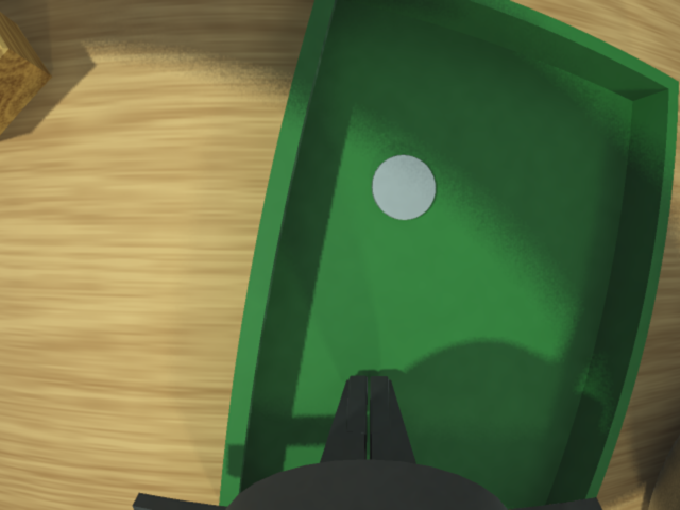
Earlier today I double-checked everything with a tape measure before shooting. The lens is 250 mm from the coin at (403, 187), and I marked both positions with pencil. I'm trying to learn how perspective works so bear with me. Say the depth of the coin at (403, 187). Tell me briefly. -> According to the information above, 250 mm.
